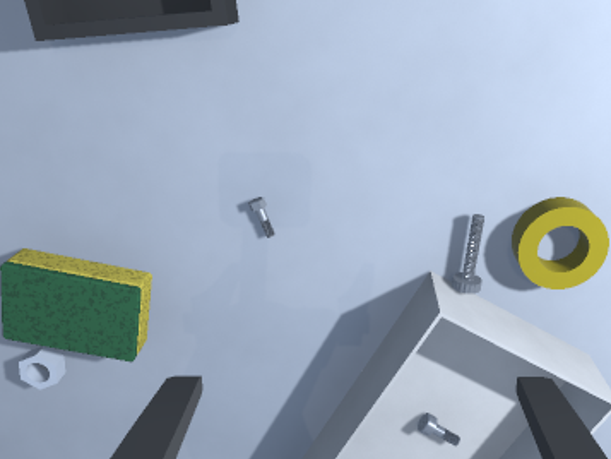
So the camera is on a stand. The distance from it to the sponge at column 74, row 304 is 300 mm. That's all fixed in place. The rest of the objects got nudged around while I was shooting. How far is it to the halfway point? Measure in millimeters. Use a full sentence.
It works out to 150 mm.
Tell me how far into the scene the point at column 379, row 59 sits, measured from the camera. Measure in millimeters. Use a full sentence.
The scene depth at the point at column 379, row 59 is 265 mm.
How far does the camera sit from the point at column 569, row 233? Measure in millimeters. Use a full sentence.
Relative to the camera, the point at column 569, row 233 sits at a depth of 286 mm.
